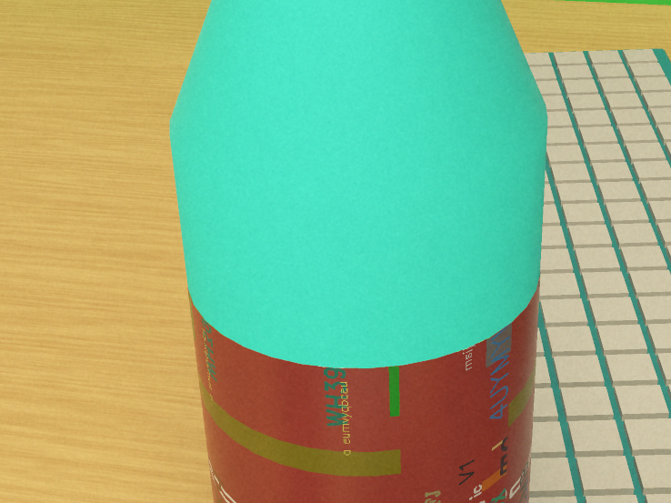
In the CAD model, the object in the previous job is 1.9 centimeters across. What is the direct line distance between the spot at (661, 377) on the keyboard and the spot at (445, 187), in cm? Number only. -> 26
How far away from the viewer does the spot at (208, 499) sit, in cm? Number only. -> 44.6
